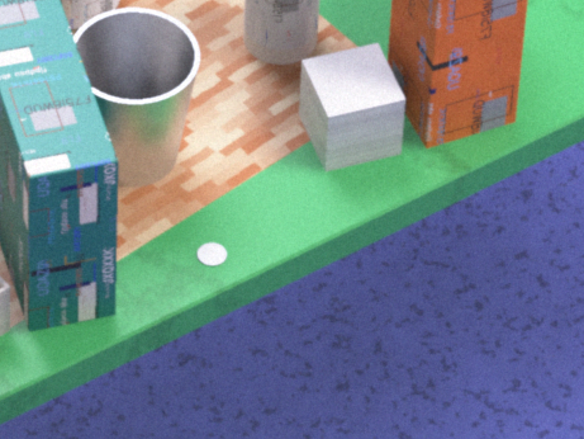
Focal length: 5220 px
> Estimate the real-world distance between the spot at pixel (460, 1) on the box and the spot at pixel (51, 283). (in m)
0.34
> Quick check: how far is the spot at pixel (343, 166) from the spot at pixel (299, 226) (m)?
0.06
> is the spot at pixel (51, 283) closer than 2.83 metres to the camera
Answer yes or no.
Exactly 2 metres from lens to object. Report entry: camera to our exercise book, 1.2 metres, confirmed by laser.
yes
